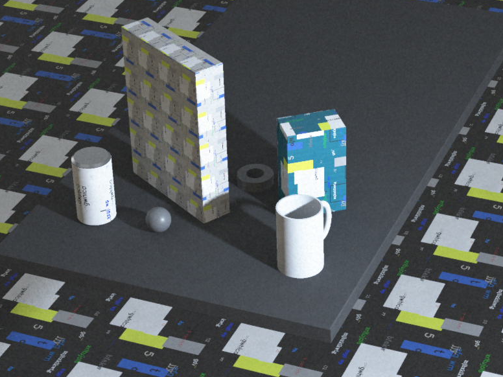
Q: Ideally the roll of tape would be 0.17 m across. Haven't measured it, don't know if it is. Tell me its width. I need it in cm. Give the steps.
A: Depth ≈ 279.1 cm
Endpoints: (237, 178), (273, 178)
Span in the image = 273 − 237 = 36 px
Focal length ≈ 1600 px
Real span = depth × span in the image / focal length = 279.1 × 36 / 1600 = 6.3 cm
